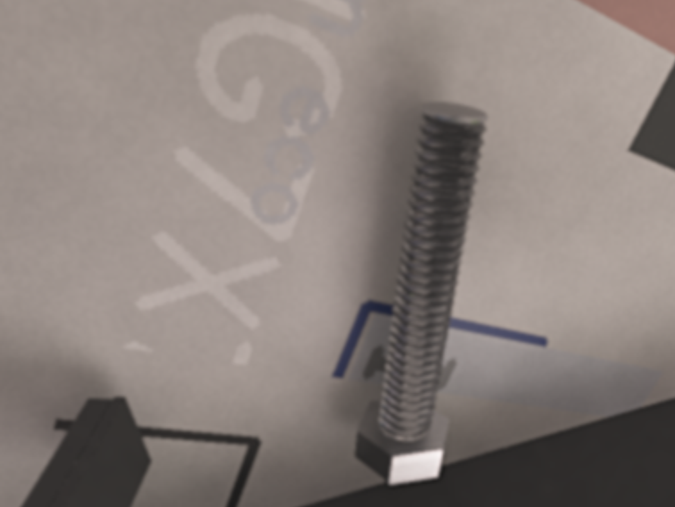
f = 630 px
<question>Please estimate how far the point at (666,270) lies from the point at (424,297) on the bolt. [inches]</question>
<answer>They're about 2.3 inches apart.</answer>
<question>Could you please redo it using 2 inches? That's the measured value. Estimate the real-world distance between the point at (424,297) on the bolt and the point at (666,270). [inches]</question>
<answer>2 inches</answer>
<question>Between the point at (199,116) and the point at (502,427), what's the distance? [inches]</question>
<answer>2.9 inches</answer>
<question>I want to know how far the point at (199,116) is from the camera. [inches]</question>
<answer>The depth is 3 inches.</answer>
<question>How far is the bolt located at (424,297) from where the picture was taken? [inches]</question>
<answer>That's 3.3 inches.</answer>
